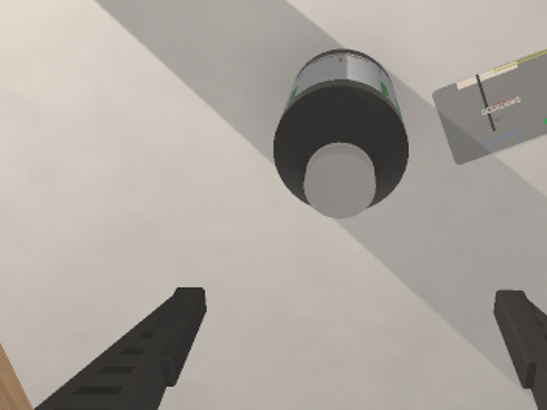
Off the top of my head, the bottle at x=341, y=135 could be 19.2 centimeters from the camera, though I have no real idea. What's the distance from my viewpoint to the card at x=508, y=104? about 34.1 centimeters
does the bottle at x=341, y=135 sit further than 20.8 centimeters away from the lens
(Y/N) Y
